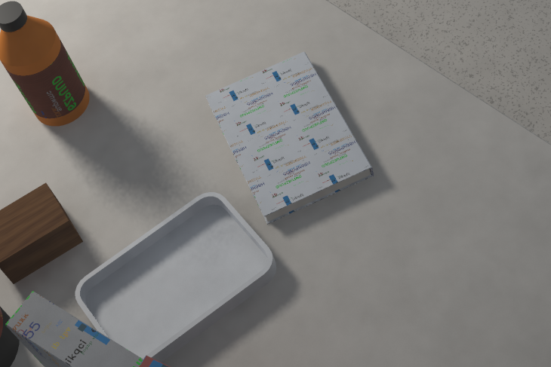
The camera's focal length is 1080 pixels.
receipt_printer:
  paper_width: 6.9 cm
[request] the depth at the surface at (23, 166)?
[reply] 117.8 cm.
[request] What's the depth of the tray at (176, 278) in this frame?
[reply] 106.1 cm.
